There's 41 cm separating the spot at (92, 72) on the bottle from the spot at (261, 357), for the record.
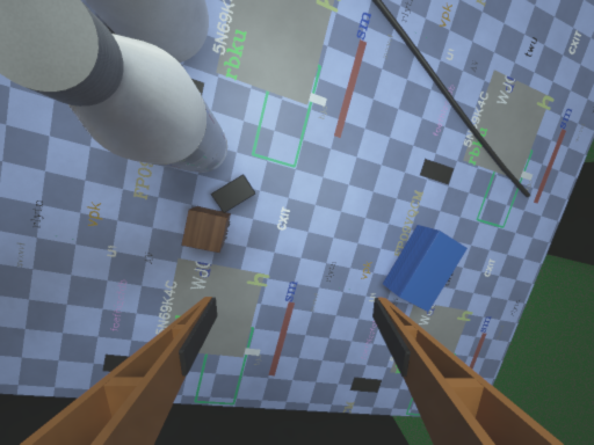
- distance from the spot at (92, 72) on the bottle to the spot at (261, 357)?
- 41 cm
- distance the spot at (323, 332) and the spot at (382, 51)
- Around 45 cm
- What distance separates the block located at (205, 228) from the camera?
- Around 28.7 cm
